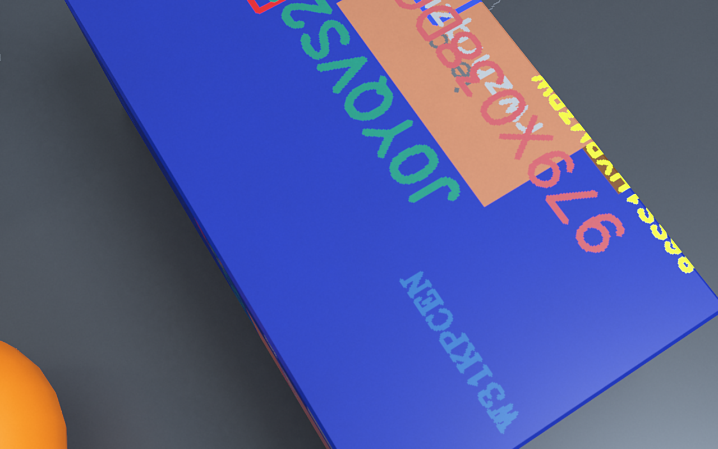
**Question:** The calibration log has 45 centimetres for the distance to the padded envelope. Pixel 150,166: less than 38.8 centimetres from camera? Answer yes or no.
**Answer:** Yes

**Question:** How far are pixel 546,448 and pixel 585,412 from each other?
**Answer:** 1.6 centimetres

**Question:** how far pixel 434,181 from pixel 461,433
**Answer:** 5.9 centimetres

